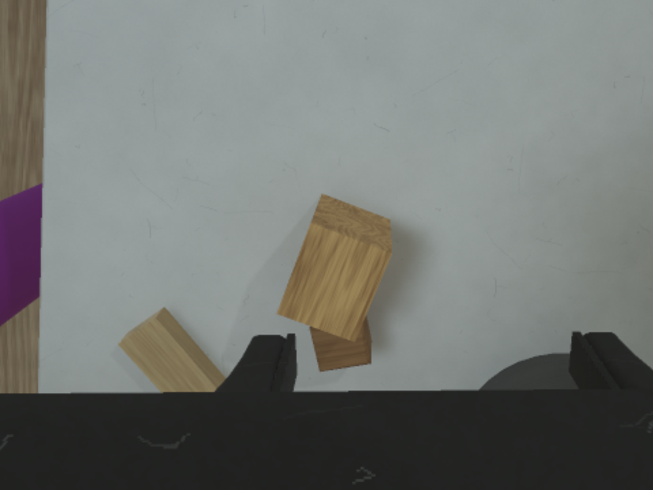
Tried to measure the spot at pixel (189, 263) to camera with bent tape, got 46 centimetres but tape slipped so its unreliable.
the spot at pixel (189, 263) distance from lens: 35 centimetres
